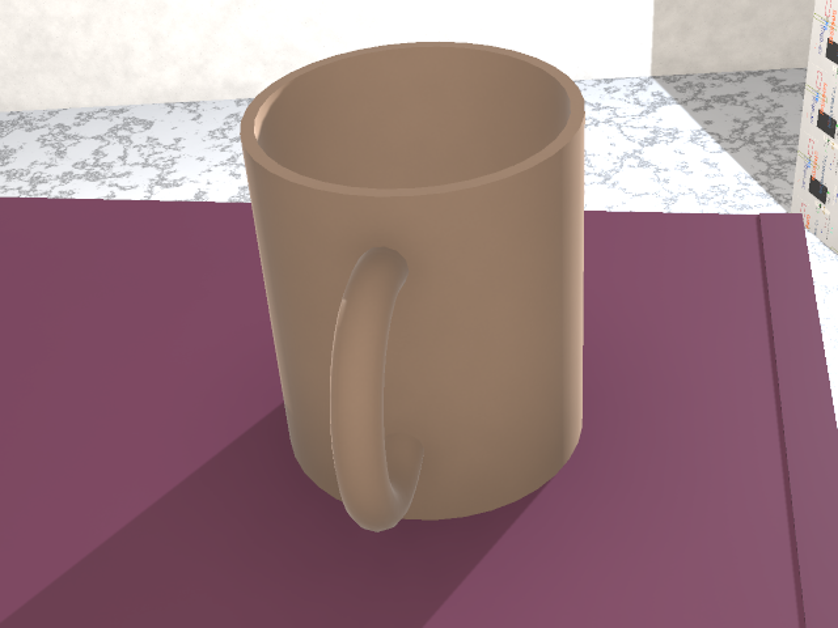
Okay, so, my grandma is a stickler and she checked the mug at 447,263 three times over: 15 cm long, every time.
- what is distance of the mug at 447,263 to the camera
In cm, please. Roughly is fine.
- Around 34 cm.
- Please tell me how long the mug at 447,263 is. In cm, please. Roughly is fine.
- 15 cm.
